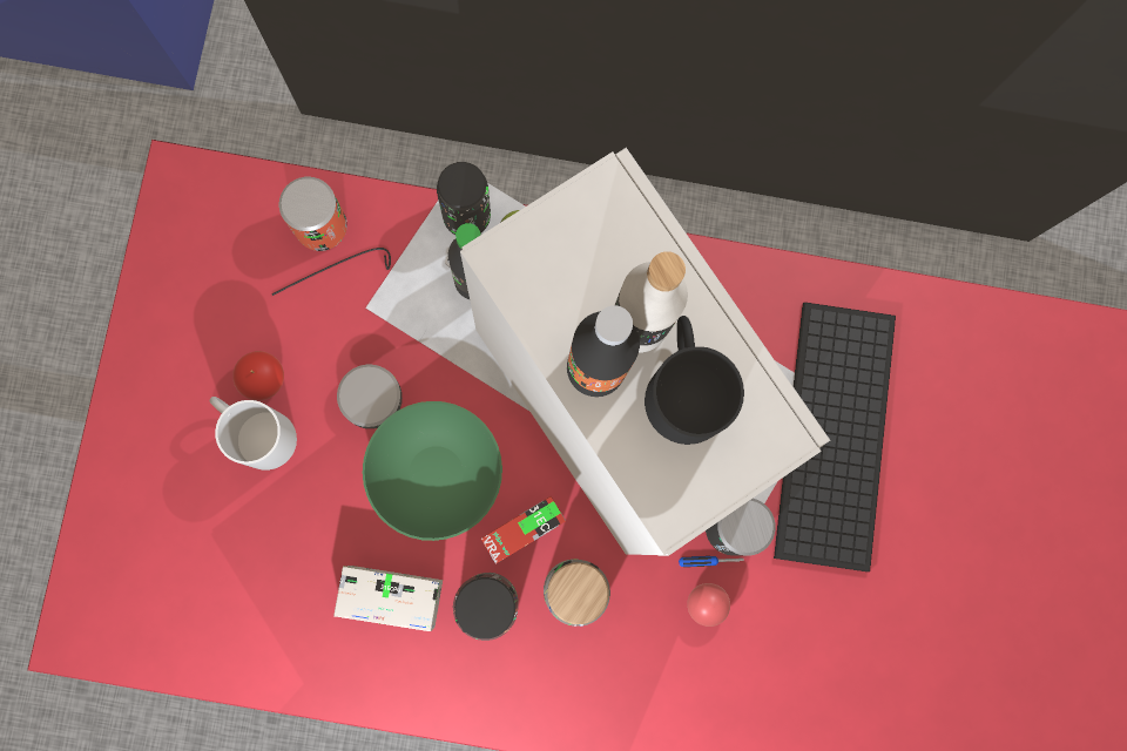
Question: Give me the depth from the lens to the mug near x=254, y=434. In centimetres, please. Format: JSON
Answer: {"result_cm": 158}

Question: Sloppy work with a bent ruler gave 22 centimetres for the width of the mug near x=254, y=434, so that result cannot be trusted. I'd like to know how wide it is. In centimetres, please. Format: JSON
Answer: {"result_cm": 10}

